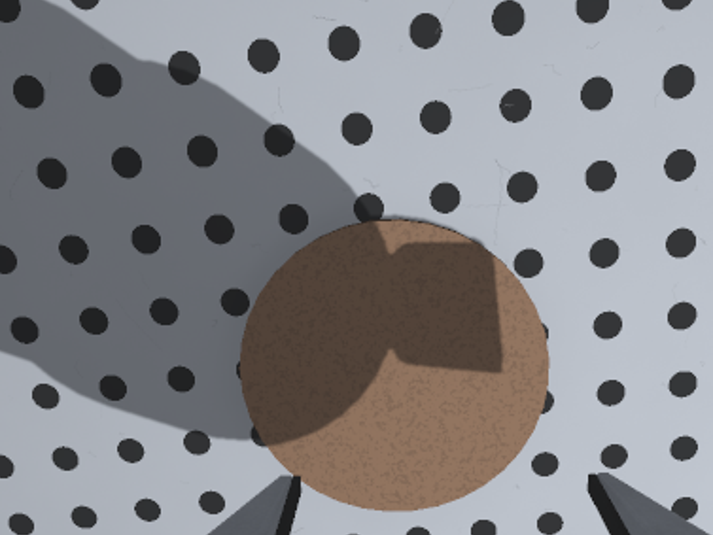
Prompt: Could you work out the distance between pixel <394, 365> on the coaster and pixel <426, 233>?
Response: About 4 centimeters, straight-line.

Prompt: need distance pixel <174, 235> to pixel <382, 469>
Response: 10 centimeters

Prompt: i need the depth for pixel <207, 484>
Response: The camera is 22 centimeters from pixel <207, 484>.

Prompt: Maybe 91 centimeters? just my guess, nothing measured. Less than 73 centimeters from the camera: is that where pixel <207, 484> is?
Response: Yes

